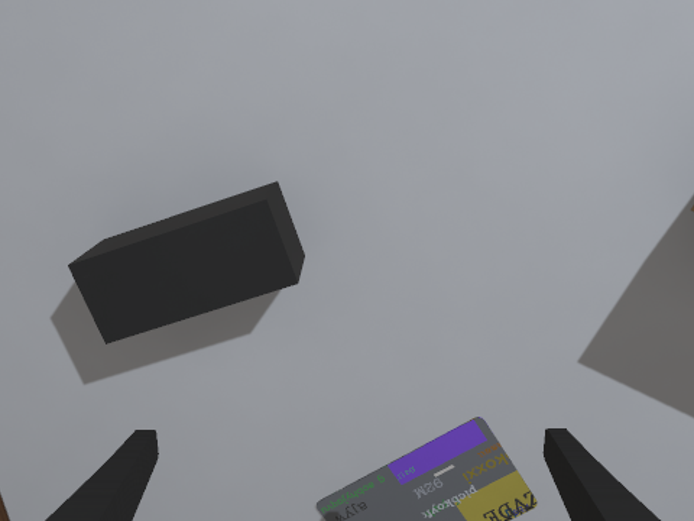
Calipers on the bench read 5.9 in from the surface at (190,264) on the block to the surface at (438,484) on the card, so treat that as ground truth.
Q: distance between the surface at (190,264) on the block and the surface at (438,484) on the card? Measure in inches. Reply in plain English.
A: Measured in 3D, the distance from the surface at (190,264) on the block to the surface at (438,484) on the card is 5.9 in.
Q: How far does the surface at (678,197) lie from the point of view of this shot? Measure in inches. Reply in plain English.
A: The surface at (678,197) sits 9.7 in from the camera.
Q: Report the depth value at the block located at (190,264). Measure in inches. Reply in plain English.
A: The depth at the block located at (190,264) is 8.7 in.
